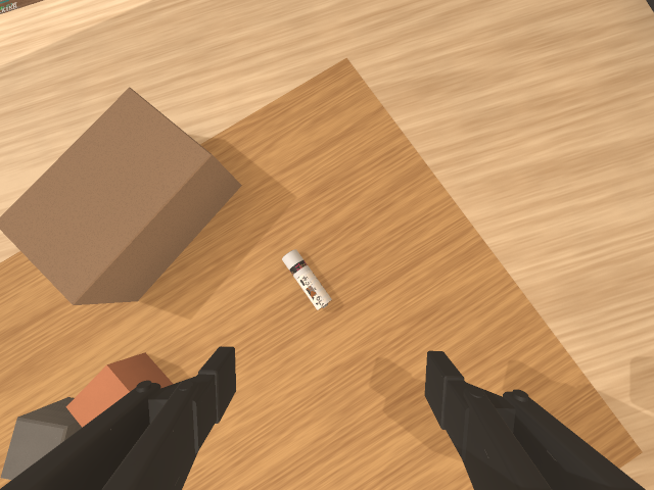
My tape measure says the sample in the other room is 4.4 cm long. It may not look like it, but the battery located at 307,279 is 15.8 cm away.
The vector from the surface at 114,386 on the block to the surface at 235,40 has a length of 23.6 cm.
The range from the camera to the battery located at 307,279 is 15.8 cm.
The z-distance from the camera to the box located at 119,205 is 13.7 cm.
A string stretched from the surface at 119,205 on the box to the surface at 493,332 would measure 21.5 cm.
